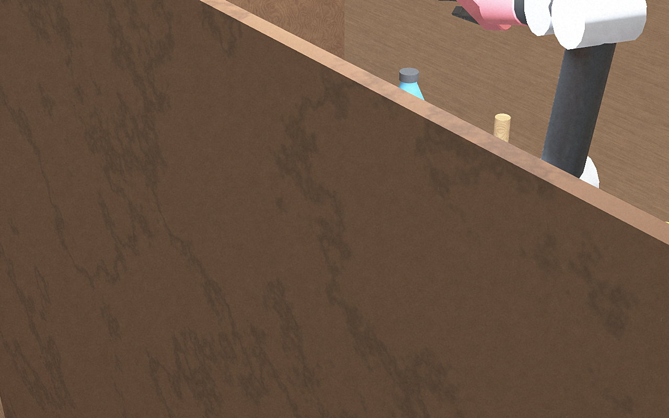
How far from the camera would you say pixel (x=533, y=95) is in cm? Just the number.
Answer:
407.5
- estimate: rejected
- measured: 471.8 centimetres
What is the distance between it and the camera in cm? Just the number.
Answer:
471.8
